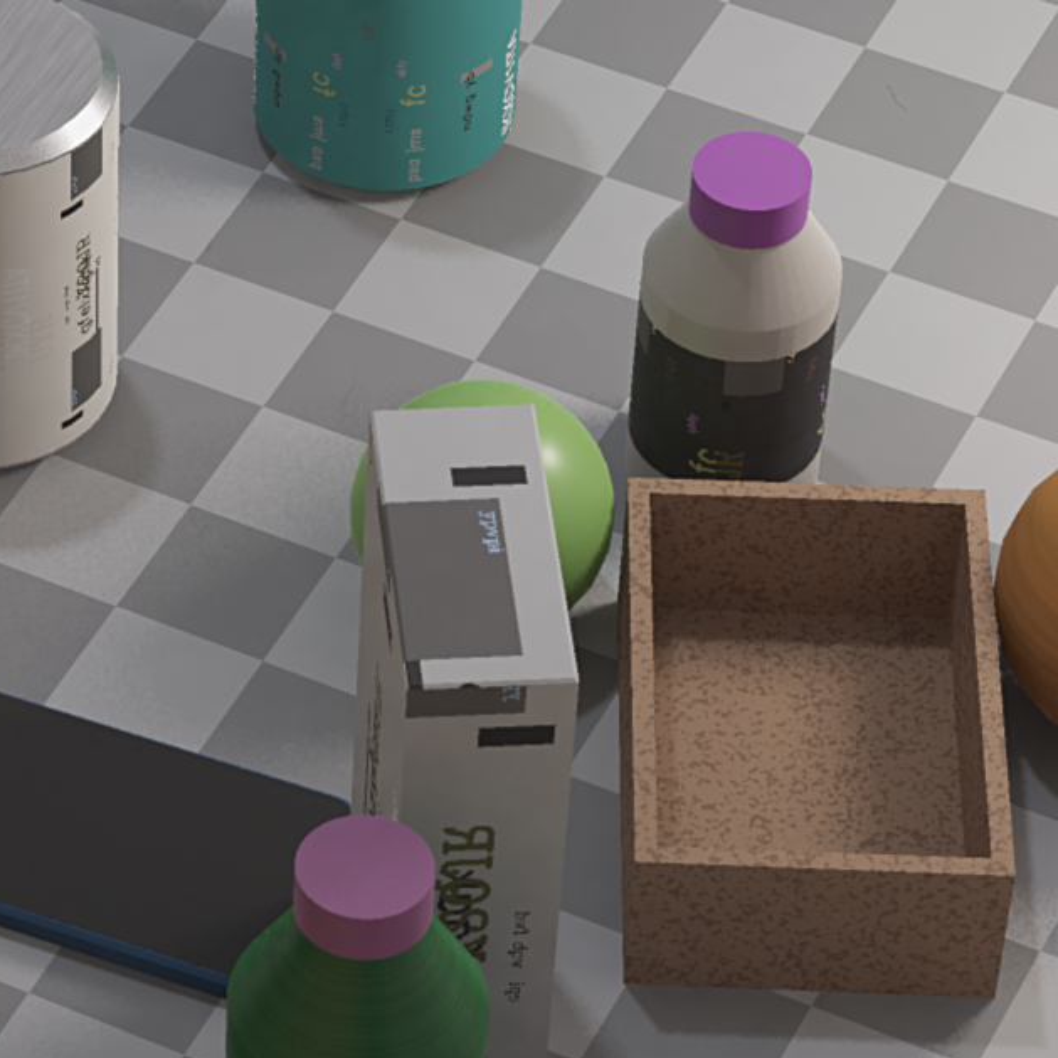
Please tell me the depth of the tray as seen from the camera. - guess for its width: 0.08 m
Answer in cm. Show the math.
True size: about 9.2 cm
Edges: (619, 738), (1003, 738)
Size in the image = 1003 - 619 = 384 px
Focal length: about 5980 px
Depth = focal length * true size / size in the image = 5980 * 9.2 / 384 = 143.3 cm
